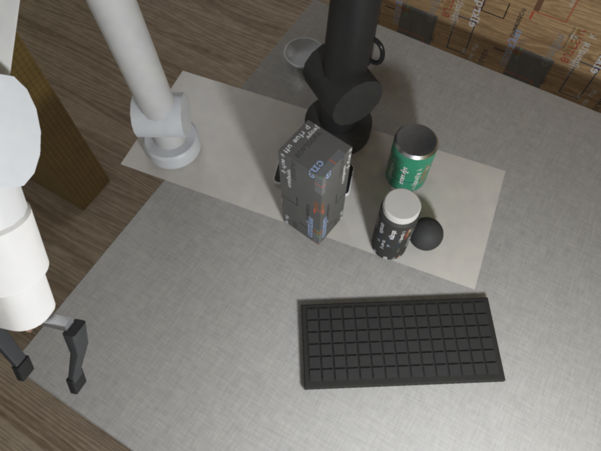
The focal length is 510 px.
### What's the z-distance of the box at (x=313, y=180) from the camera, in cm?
71.5 cm

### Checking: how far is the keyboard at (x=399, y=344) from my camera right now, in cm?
78.9 cm

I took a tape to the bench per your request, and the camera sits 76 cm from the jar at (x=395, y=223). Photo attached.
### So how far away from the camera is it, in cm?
76 cm

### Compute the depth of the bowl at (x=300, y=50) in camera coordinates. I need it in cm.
109.2 cm

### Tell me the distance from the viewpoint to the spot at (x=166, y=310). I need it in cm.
83.9 cm

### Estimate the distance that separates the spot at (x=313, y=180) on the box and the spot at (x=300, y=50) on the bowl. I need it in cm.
48.3 cm

